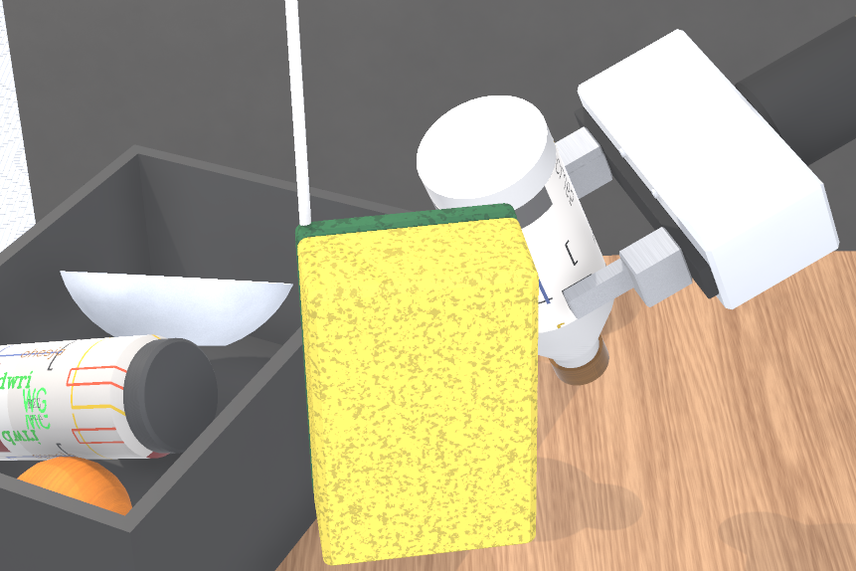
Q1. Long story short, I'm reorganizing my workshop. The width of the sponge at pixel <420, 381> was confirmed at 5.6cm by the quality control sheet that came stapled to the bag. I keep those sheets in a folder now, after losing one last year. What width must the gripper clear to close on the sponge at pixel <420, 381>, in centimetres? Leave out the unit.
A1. 5.6

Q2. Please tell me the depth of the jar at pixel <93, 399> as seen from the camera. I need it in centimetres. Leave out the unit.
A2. 91.6

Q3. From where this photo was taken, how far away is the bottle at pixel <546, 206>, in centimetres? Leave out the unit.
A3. 82.8

